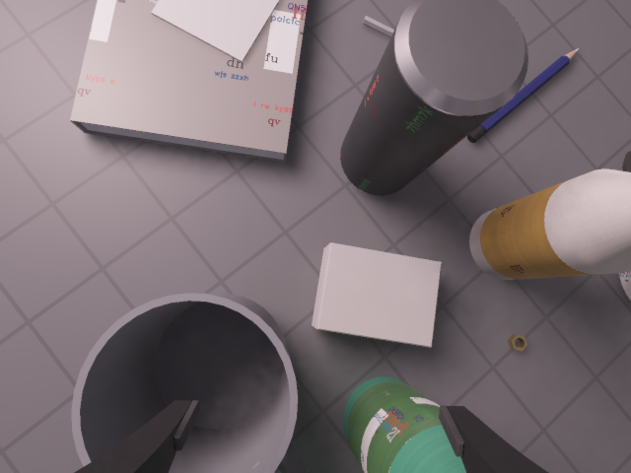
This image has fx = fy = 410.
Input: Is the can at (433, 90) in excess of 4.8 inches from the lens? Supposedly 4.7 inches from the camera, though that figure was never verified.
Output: yep
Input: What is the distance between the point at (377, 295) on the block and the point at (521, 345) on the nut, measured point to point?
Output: I get 4.5 inches.
